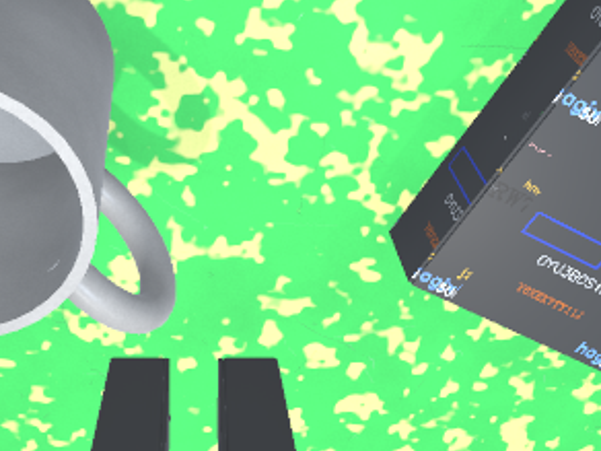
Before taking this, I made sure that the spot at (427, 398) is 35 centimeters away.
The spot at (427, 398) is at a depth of 35 centimeters.
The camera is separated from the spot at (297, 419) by 34.8 centimeters.
